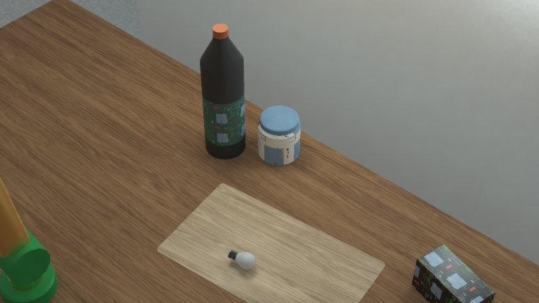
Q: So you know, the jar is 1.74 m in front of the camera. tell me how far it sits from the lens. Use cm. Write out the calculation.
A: Depth = 174.0 cm (your figure)
No estimate is needed, so the answer is 174.0 cm.
